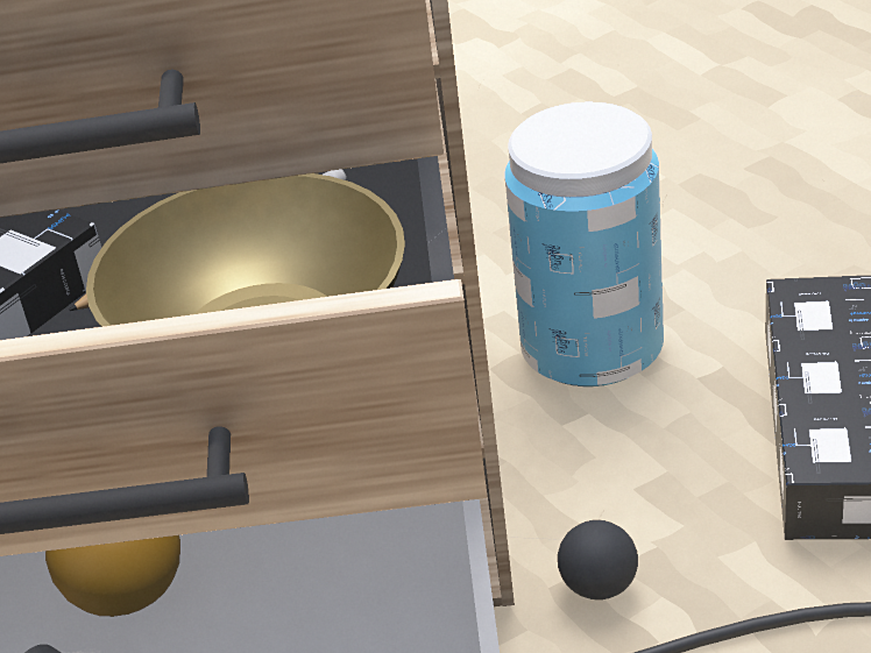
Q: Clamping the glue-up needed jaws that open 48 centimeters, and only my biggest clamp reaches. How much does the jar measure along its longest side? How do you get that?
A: Depth ≈ 96.2 cm
Opposite edges: (578, 102), (591, 385)
Apparent size = sqrt((591 - 578)^2 + (385 - 102)^2) = 283 px
Focal length ≈ 1720 px
True size = depth * apparent size / focal length = 96.2 * 283 / 1720 = 15.8 cm
